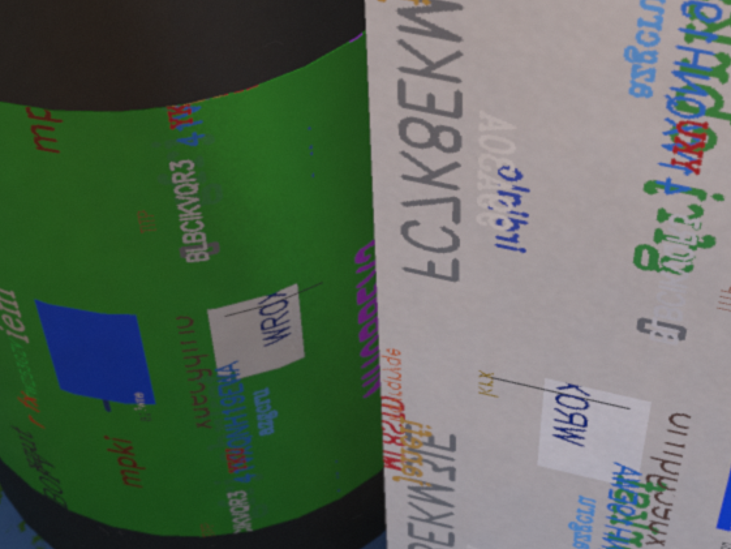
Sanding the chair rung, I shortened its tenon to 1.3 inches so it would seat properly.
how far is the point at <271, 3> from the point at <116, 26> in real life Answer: Approx. 0.5 inches.
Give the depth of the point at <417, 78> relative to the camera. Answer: Approx. 5.2 inches.
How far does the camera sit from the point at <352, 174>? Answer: Approx. 6.6 inches.
